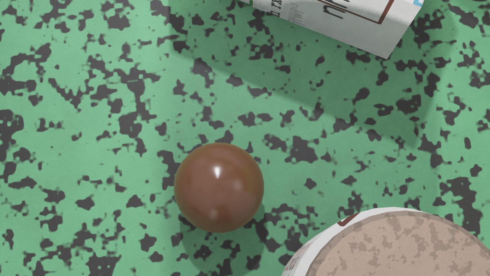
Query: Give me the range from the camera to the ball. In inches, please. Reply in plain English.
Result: Close to 11.7 inches.
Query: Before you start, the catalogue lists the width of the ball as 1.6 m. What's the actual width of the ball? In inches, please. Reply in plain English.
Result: That 1.6 m doesn't fit this picture. I'd estimate 1.6 inches.
